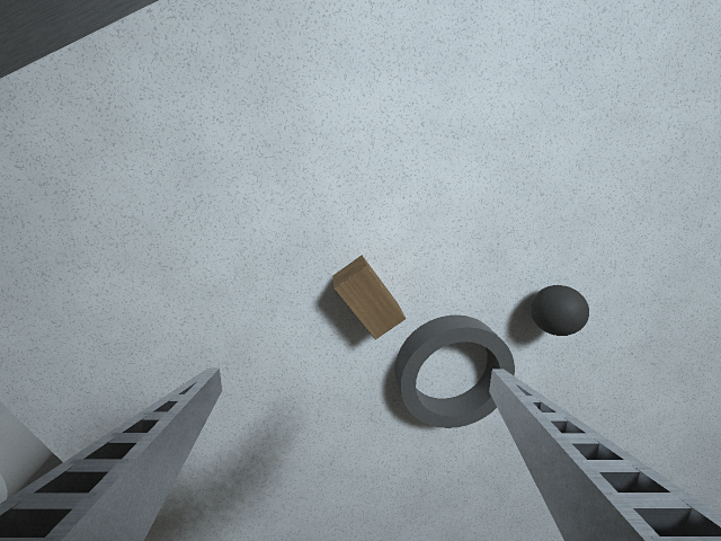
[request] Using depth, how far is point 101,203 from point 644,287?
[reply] Roughly 46 centimeters in a straight line.
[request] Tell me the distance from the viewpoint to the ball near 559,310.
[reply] About 25.8 centimeters from the camera.
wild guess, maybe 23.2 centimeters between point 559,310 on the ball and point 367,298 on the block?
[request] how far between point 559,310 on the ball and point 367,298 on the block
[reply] About 15.3 centimeters, straight-line.
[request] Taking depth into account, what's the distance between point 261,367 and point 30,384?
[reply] About 18.6 centimeters apart.
